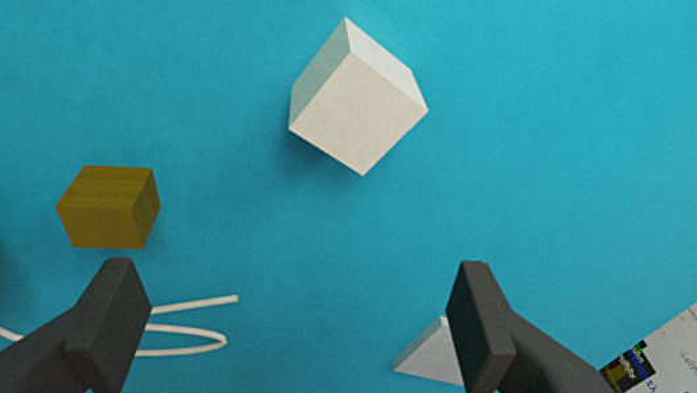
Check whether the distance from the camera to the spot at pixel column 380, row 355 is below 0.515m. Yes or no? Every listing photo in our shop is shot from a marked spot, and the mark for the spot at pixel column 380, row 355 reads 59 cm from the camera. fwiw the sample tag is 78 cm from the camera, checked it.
No.

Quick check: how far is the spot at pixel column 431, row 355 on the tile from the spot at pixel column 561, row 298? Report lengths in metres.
Straight line: 0.177m.

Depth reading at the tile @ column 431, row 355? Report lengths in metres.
It's 0.57m away.

